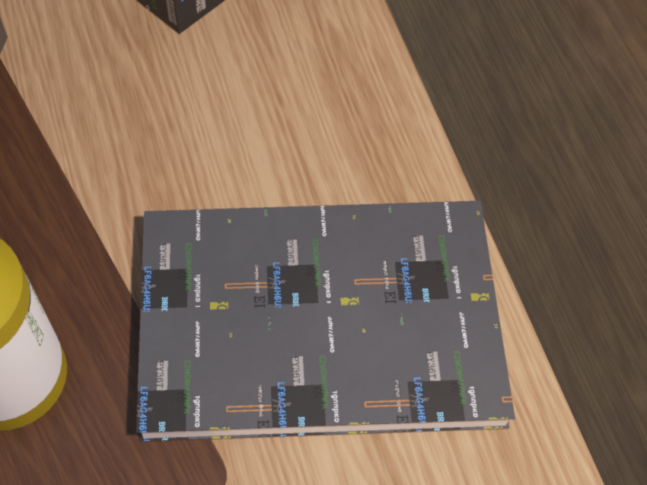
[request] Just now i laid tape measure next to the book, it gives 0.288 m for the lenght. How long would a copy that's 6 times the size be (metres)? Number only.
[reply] 1.728
